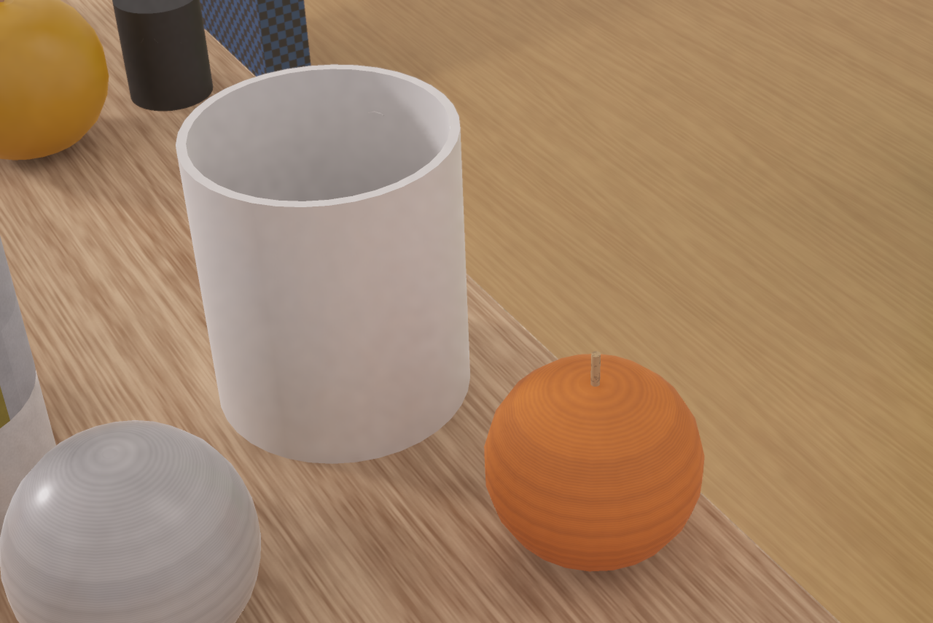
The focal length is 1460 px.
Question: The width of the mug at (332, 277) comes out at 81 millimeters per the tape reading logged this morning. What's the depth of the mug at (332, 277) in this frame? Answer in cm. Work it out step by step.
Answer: Actual size ≈ 8.1 cm (as stated)
Edges: (199, 285), (464, 241)
Apparent size = √((464 − 199)² + (285 − 241)²) = 269 px
Distance from the camera = focal length × actual size / apparent size = 1460 × 8.1 / 269 = 44.0 cm
